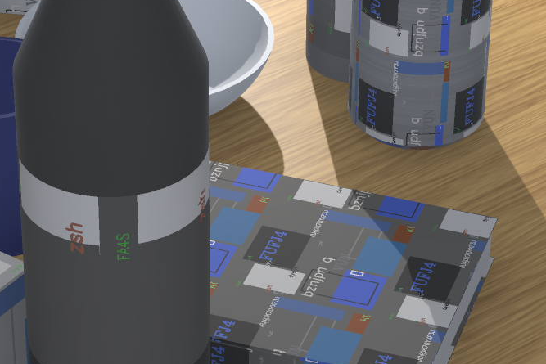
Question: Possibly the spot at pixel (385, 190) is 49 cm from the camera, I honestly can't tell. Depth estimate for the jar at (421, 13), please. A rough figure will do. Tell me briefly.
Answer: About 114 cm.

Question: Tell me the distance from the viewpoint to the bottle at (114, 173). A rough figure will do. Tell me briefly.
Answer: Depth: 88 cm.

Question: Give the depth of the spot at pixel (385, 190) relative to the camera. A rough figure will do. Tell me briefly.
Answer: Looks like 116 cm.

